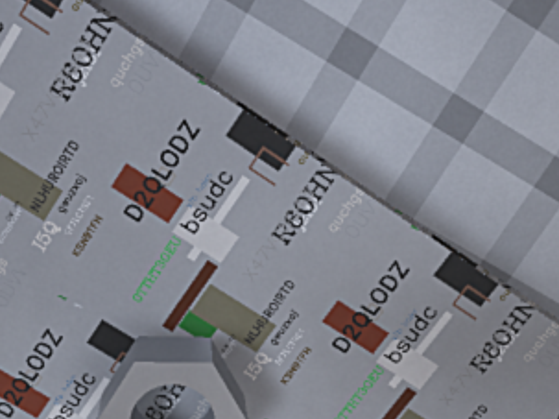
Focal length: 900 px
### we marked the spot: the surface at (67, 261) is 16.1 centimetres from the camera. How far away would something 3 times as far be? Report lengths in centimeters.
48.3

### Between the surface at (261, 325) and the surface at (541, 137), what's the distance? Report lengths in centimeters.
6.5

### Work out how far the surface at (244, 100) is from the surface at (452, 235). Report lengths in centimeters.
4.9

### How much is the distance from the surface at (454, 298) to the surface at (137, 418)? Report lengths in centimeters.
6.4

